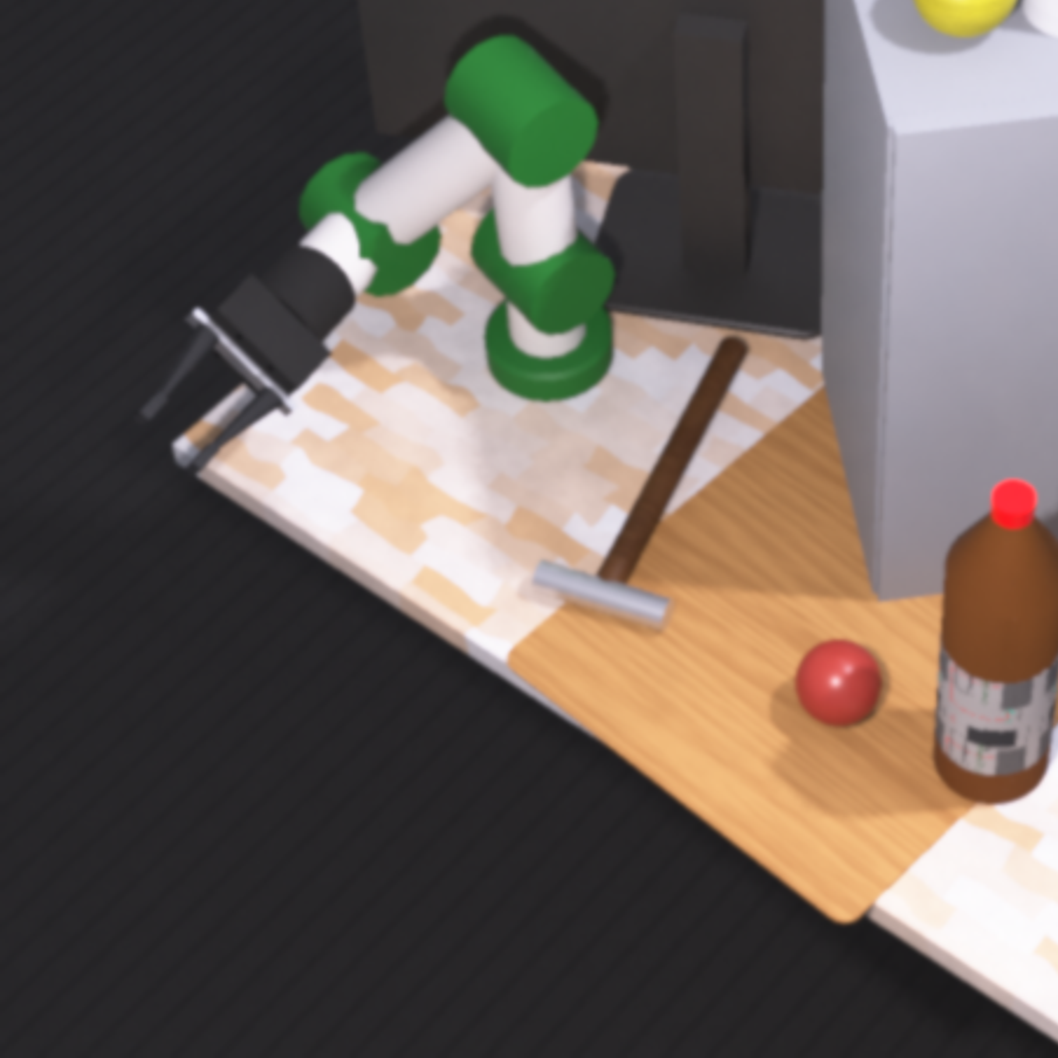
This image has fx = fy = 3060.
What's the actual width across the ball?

0.06 meters

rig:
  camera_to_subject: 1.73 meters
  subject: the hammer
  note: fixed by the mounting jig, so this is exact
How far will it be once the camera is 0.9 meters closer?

0.83 meters

